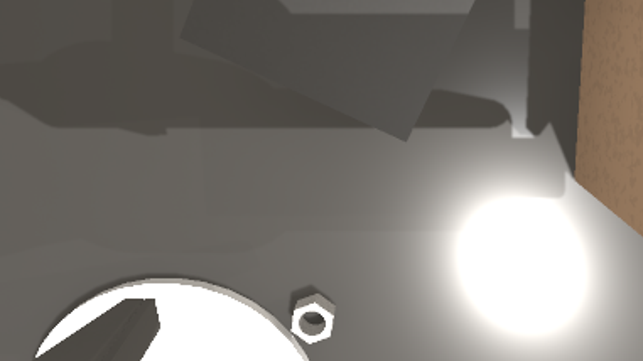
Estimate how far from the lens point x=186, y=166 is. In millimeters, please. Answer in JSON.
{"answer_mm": 177}

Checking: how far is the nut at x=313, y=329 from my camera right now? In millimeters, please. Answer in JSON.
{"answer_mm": 183}

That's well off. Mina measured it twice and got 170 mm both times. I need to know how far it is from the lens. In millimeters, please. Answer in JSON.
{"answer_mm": 170}

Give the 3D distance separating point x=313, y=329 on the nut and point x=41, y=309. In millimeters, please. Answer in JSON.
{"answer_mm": 85}

